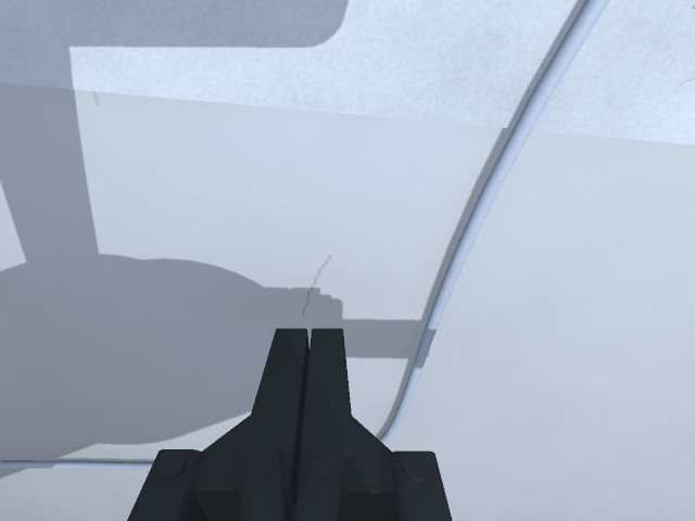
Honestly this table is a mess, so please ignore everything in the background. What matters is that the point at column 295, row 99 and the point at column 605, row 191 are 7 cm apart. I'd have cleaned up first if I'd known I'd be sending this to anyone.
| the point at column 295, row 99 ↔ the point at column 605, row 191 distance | 7 cm |
